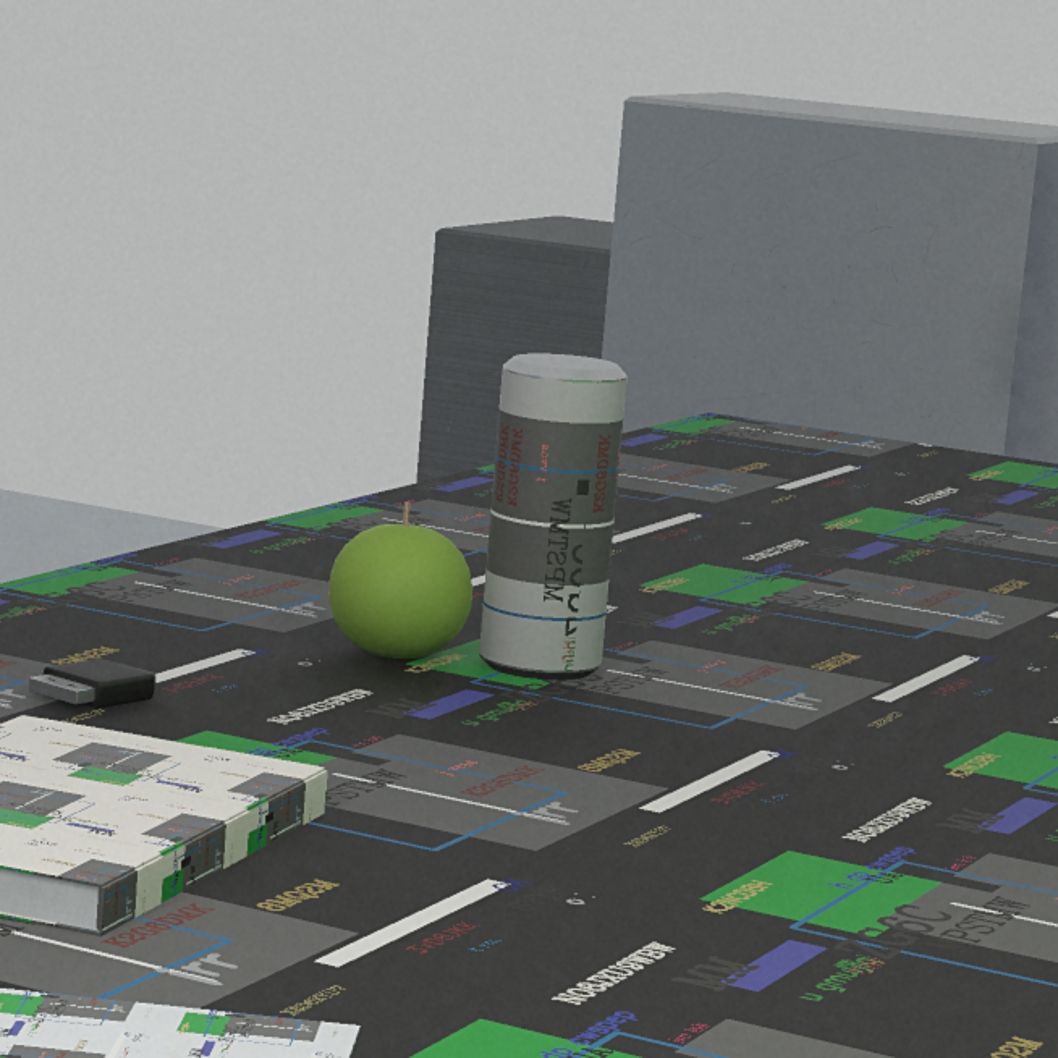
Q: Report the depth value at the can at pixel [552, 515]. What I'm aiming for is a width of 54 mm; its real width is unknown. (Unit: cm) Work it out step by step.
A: True size ~ 5.2 cm
Edges: (491, 511), (613, 522)
Size in the image = sqrt((613 - 491)**2 + (522 - 511)**2) = 122 px
Focal length ~ 3480 px
Depth = focal length * true size / size in the image = 3480 * 5.2 / 122 = 148.3 cm
